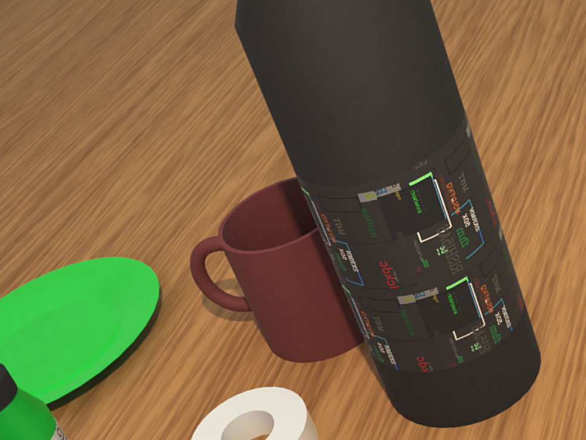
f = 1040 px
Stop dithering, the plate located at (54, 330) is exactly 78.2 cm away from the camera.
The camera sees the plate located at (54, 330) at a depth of 78.2 cm.
